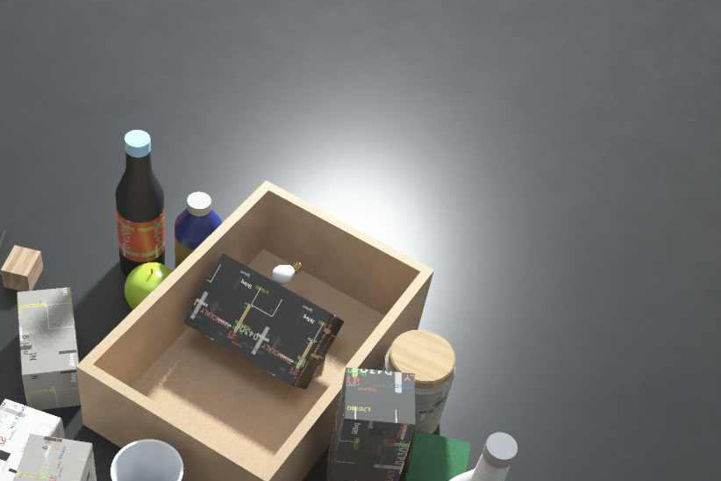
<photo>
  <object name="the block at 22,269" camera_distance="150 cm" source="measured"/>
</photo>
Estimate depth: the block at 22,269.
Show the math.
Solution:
Depth ≈ 150.0 cm, as given
Answer: 150.0 cm
